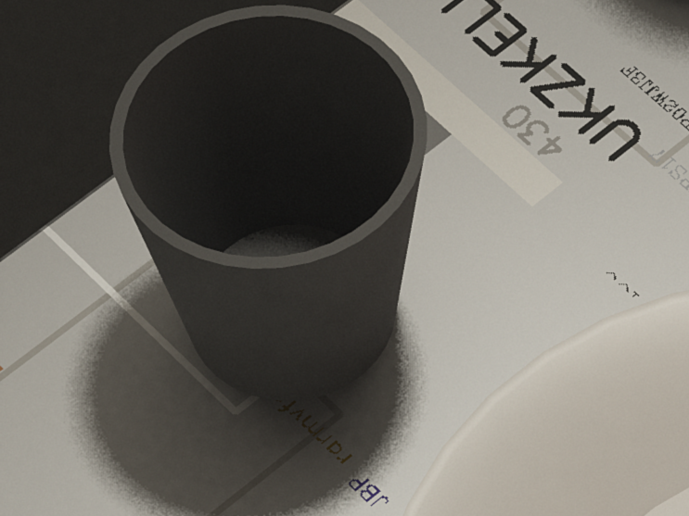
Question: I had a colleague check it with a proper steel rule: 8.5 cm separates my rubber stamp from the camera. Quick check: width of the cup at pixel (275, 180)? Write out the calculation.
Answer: Depth ≈ 94.7 cm
Edge pixels: (153, 260), (426, 131)
Apparent size = √((426 - 153)² + (260 - 131)²) = 302 px
Focal length ≈ 4230 px
Real size = depth · apparent size / focal length = 94.7 · 302 / 4230 = 6.8 cm
